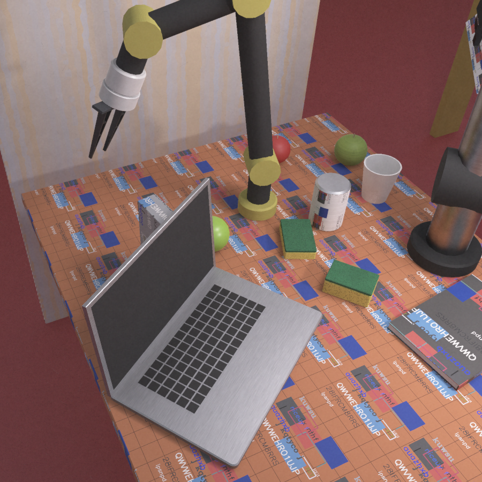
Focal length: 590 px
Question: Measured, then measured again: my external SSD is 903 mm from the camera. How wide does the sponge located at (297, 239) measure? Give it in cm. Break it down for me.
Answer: Depth ≈ 122.8 cm
Opposite edges: (281, 239), (314, 239)
Size in pixels = 314 − 281 = 33 px
True size = depth × size in pixels / focal length = 122.8 × 33 / 590 = 6.9 cm
